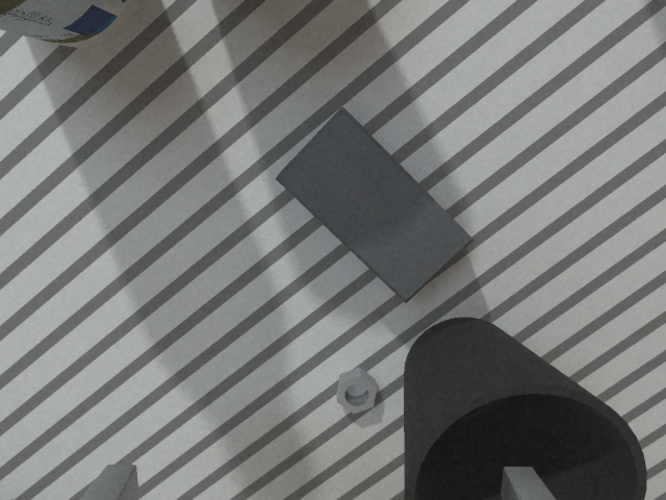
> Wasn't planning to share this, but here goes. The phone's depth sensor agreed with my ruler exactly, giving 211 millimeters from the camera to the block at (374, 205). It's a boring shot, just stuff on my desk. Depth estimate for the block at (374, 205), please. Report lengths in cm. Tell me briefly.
The block at (374, 205) is at a depth of 21.1 centimetres.
